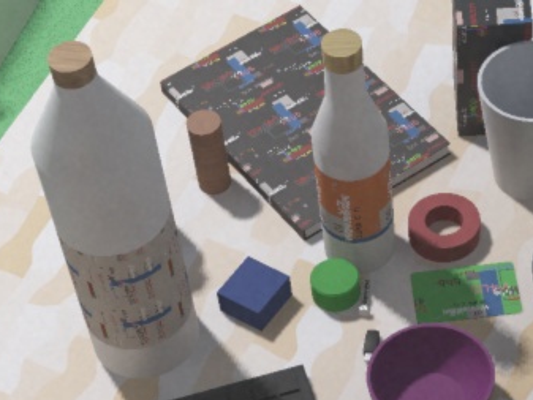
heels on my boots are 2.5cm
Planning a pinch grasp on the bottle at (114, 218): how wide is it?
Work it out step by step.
Depth ≈ 118.8 cm
Edge pixels: (53, 222), (167, 195)
Size in the image = sqrt((167 - 53)^2 + (222 - 195)^2) = 117 px
Focal length ≈ 1640 px
Physical size = depth * size in the image / focal length = 118.8 * 117 / 1640 = 8.5 cm
